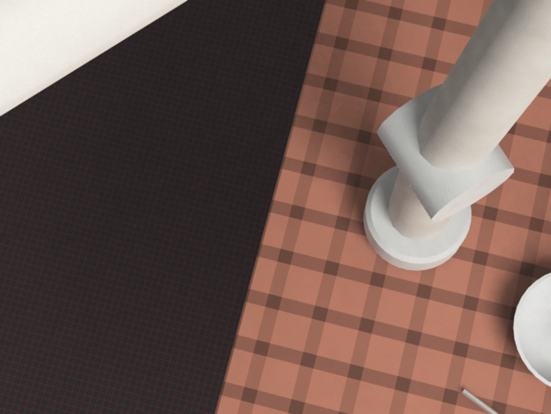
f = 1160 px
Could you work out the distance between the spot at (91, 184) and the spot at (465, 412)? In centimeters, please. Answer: approx 111 cm
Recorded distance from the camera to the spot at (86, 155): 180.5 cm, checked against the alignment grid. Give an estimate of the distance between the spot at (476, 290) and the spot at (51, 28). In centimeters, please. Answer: Straight line: 66.9 cm.
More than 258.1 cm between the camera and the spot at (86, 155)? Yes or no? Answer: no
